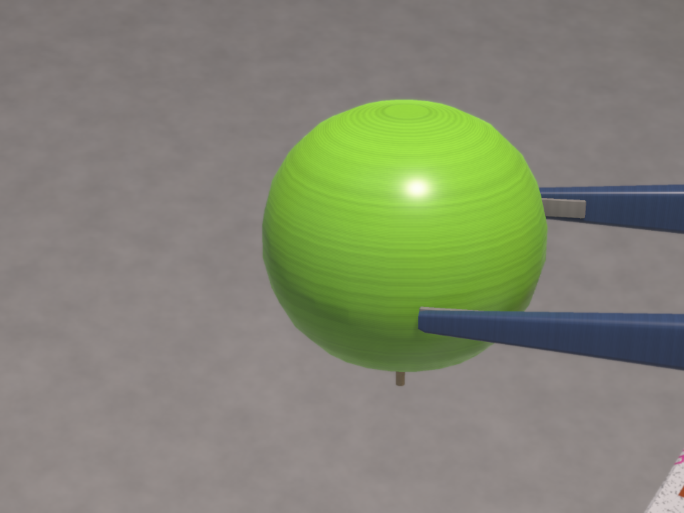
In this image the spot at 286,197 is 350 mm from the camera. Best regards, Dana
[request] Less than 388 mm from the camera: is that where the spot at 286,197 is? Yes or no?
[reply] yes
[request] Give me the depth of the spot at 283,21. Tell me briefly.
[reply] Depth: 2602 mm.
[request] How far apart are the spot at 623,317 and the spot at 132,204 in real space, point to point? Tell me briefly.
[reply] I get 1852 mm.
